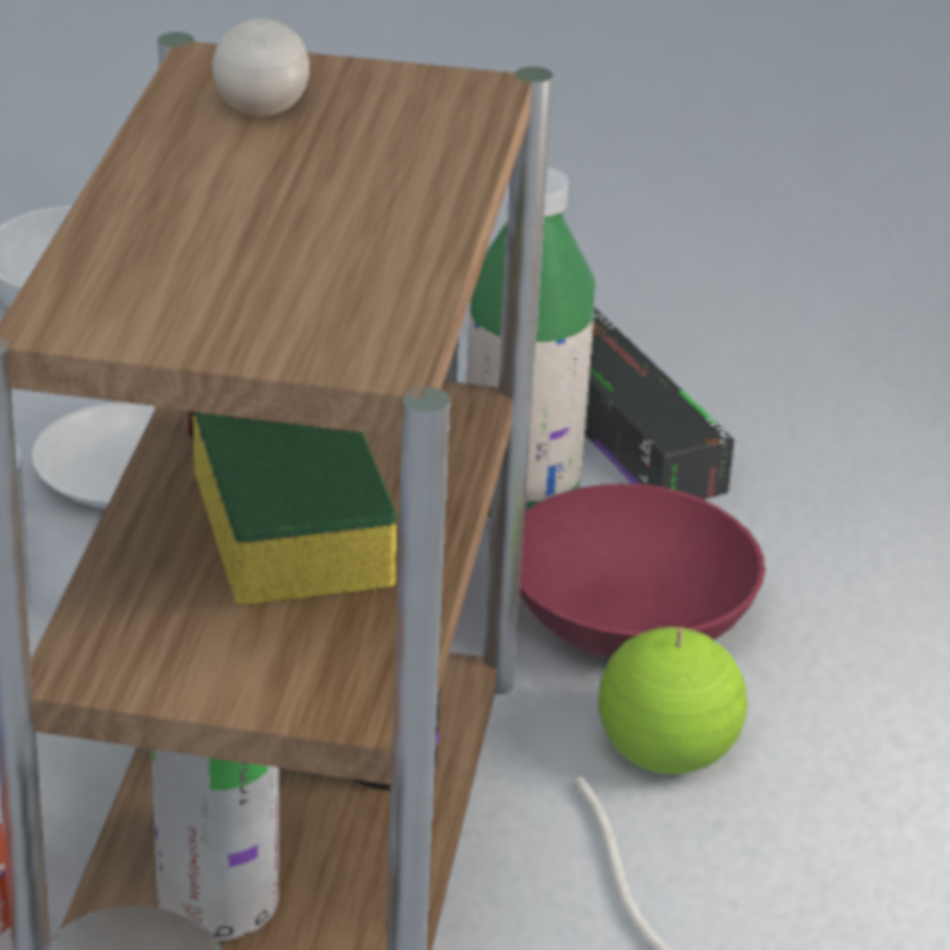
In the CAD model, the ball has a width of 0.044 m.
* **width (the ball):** 0.044 m
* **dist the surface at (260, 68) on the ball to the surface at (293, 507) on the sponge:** 0.204 m
